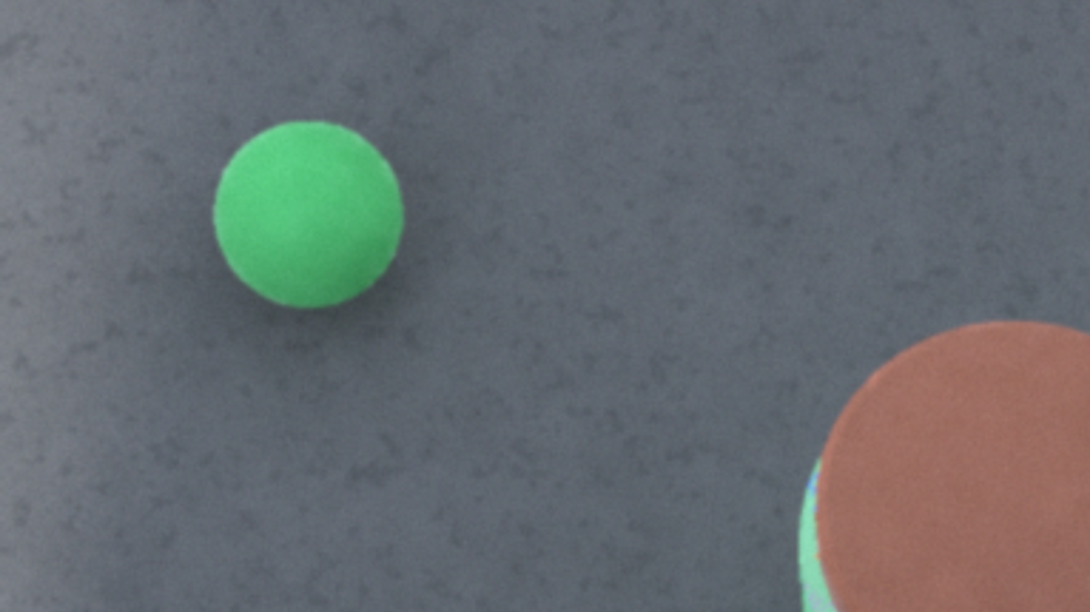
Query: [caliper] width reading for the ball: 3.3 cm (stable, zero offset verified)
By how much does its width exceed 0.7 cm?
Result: 2.6 cm
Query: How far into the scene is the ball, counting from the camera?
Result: ~73.4 cm
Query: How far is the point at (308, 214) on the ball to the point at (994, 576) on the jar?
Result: ~17.7 cm
